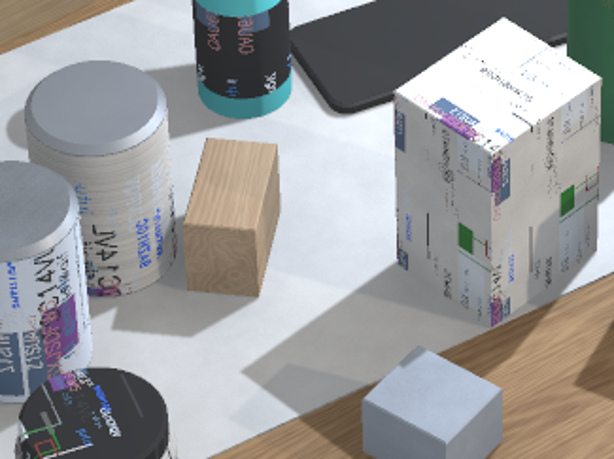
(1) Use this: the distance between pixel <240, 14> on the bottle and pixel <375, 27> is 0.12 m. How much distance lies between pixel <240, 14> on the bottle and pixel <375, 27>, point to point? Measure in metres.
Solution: 0.12
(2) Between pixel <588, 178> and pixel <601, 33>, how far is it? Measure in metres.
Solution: 0.09
